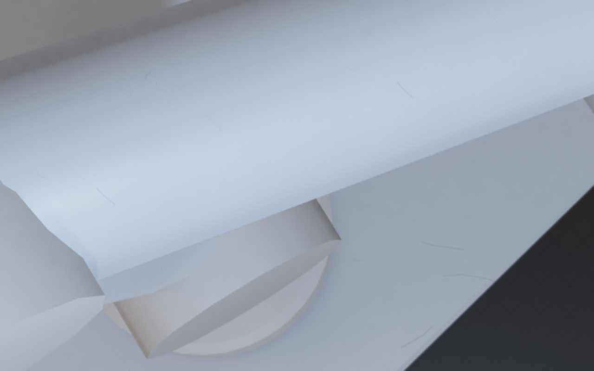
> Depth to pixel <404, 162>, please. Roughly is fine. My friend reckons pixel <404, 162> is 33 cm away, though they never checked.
45 cm
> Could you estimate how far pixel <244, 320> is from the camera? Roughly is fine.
65 cm
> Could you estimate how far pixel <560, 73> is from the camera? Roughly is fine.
45 cm
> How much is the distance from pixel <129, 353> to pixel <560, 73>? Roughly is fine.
29 cm
